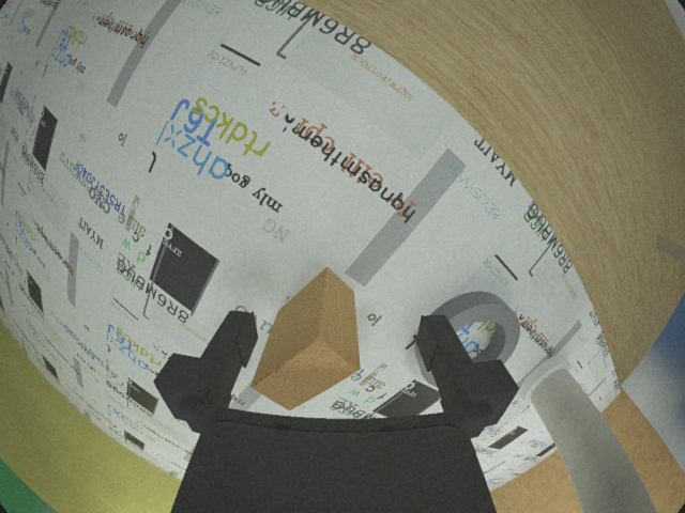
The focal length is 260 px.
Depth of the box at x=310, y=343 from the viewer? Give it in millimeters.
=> 131 mm
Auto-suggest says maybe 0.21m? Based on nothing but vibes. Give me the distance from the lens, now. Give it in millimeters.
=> 131 mm
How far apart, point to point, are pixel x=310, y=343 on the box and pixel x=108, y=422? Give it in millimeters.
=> 728 mm
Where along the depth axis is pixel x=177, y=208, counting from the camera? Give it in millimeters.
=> 198 mm
